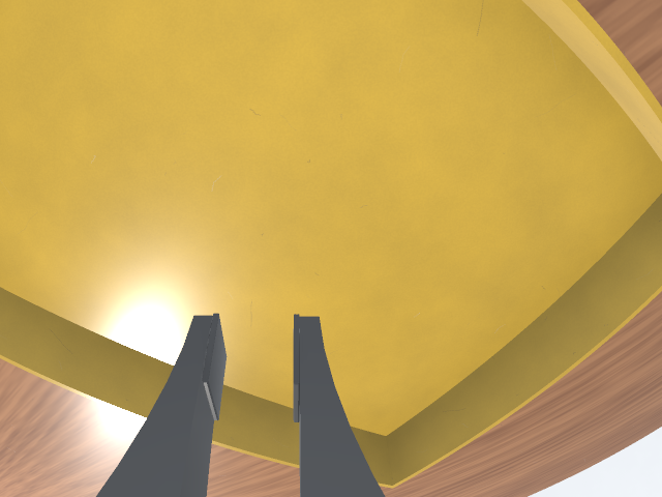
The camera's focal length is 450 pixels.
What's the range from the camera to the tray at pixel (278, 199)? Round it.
Roughly 7in from the viewpoint.
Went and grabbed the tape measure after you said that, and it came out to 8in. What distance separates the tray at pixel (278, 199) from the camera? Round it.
The stated value is 8in.
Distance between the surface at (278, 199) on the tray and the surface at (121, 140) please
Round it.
3in
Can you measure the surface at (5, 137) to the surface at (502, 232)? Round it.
I get 10in.
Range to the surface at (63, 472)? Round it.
Depth: 16in.
